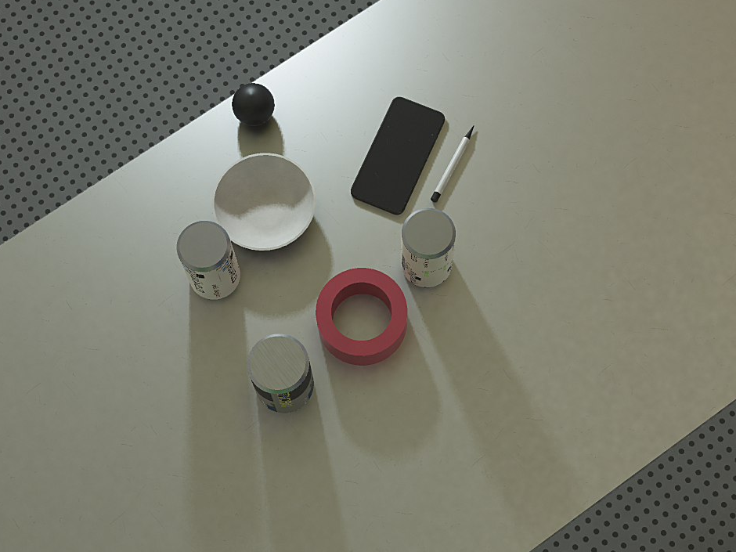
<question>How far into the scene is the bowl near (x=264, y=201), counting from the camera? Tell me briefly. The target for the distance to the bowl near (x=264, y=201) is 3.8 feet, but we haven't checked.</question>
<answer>Looks like 6.1 feet.</answer>
